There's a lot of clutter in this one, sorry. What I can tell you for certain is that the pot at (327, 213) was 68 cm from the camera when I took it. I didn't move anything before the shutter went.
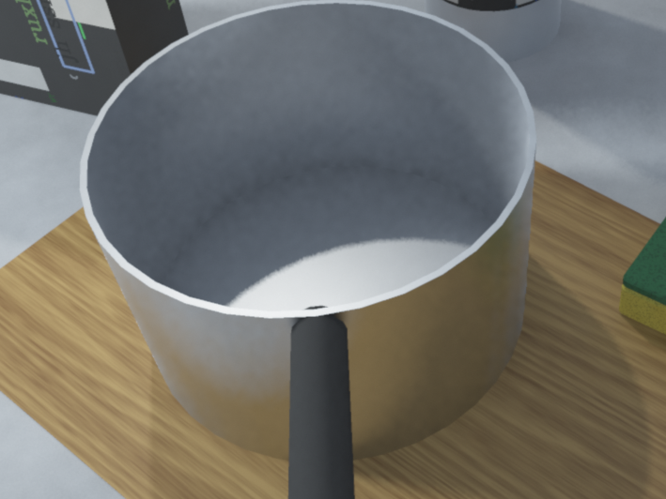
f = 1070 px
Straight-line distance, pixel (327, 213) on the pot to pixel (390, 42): 11.9 cm.
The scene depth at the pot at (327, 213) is 68 cm.
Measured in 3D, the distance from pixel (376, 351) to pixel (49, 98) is 39.5 cm.
